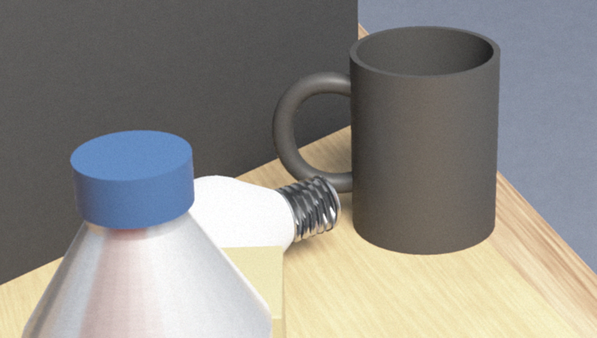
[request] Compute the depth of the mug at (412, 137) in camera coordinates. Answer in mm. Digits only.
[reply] 606
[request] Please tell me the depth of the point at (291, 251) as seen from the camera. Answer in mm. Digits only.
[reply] 638
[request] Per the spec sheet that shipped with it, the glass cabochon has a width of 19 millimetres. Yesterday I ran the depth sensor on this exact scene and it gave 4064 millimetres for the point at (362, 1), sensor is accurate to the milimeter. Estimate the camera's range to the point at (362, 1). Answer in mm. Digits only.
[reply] 4064
